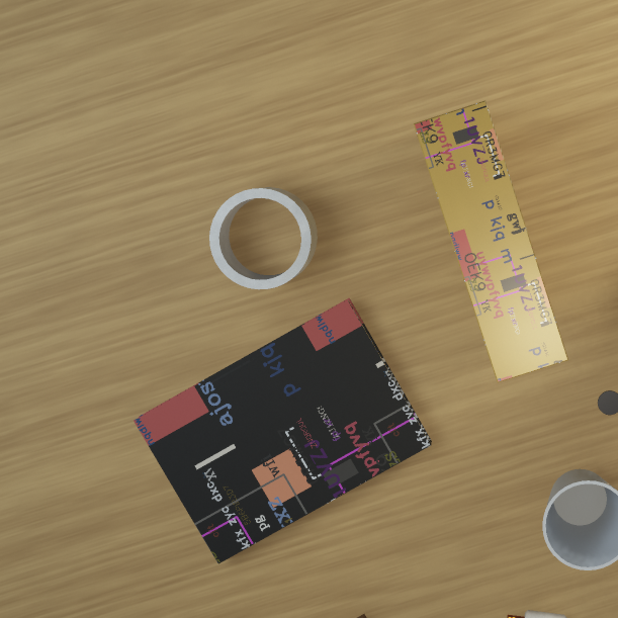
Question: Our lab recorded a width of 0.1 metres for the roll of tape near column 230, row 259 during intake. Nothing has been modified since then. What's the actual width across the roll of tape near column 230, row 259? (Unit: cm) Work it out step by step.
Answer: Real size ≈ 10.0 cm (your figure)
There's nothing to calculate: the width is 10.0 cm.
